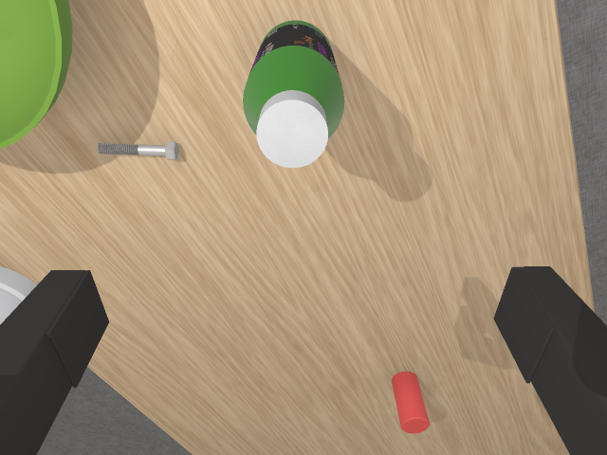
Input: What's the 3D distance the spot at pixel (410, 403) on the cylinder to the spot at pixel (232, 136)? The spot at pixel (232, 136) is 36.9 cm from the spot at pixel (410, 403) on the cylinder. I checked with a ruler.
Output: 36.9 cm
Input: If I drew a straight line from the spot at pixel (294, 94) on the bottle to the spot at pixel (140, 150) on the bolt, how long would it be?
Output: 20.3 cm
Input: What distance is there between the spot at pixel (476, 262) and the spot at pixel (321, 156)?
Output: 20.2 cm
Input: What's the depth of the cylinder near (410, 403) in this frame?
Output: 50.2 cm
